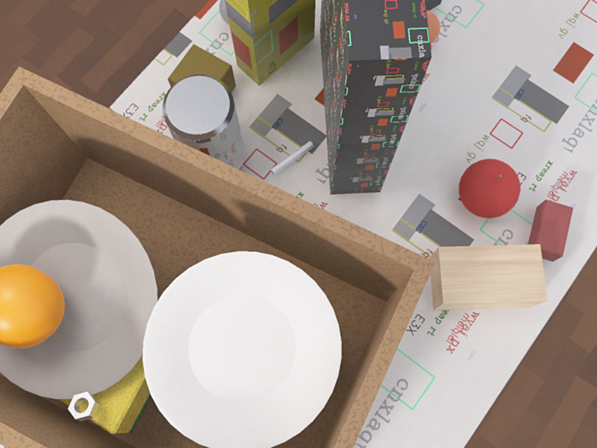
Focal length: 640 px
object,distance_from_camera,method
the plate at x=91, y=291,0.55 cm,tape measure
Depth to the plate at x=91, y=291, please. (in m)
It looks closer to 0.551 metres, so I'd double-check that 0.55 cm.
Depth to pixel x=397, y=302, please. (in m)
0.505 metres
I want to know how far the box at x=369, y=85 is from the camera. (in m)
0.448 metres
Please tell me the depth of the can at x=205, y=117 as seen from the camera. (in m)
0.577 metres
